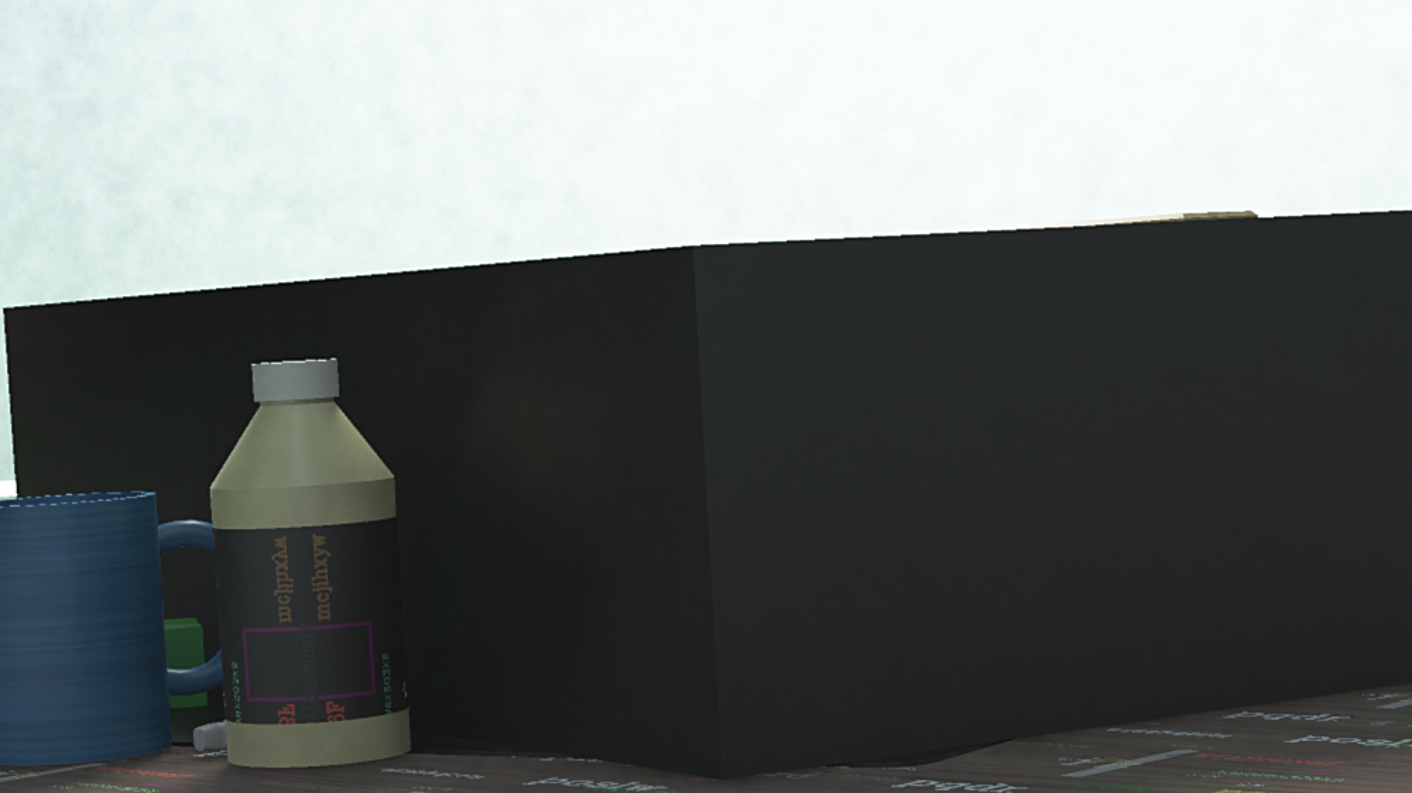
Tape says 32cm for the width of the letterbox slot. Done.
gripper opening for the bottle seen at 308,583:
6.4cm
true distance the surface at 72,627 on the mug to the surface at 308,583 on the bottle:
10.3cm
